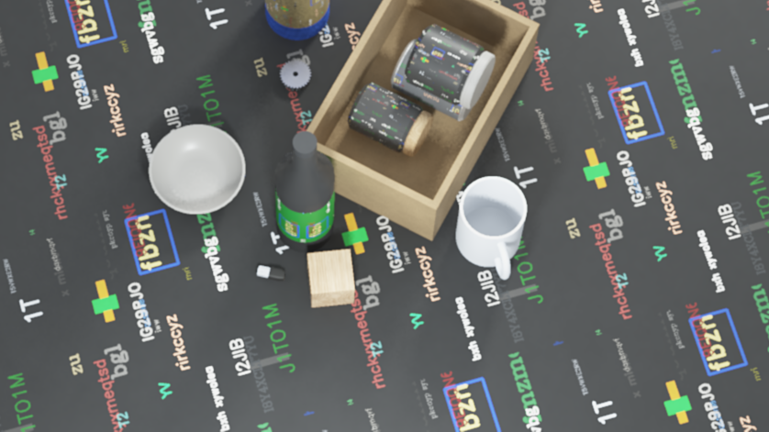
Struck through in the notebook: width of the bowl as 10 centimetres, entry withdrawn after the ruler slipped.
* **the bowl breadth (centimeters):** 13
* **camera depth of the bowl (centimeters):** 356
